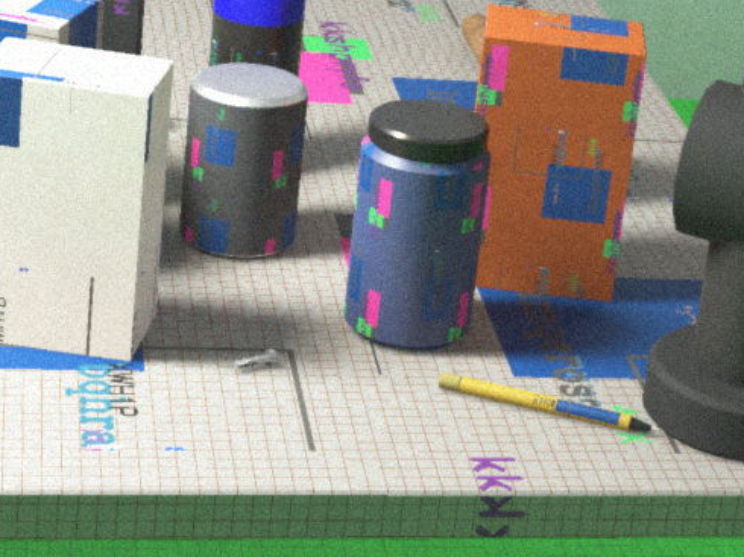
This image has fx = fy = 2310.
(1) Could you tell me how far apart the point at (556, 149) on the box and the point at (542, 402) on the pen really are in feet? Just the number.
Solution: 0.6
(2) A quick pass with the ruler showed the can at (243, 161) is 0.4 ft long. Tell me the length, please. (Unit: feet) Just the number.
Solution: 0.4
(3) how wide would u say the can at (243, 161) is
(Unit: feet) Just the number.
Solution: 0.2
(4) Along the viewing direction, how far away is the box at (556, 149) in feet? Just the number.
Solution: 4.7
